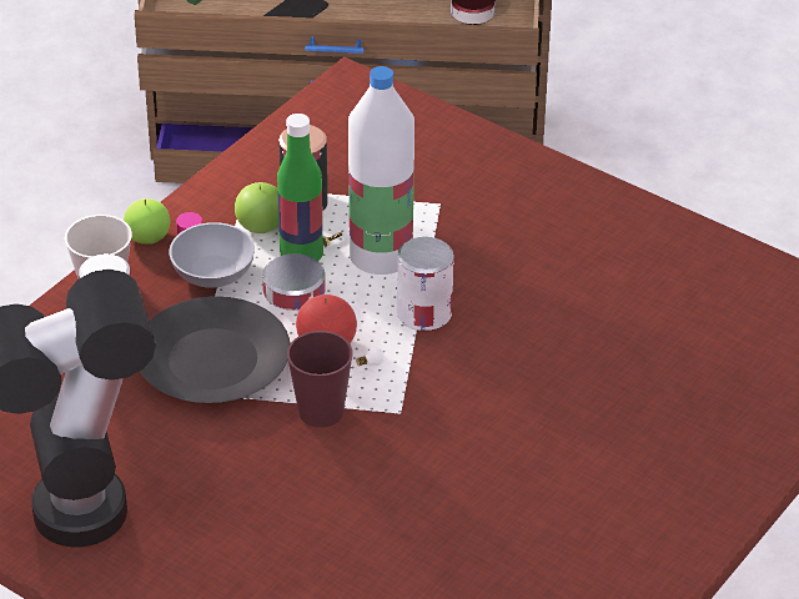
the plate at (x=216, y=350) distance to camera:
3.16 metres
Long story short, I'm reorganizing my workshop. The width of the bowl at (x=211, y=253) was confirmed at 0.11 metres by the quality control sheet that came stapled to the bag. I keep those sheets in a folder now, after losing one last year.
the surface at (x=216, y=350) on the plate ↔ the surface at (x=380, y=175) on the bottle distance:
0.3 metres
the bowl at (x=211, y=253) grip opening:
0.11 metres
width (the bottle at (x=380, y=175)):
0.08 metres
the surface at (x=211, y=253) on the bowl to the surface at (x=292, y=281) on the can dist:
0.14 metres
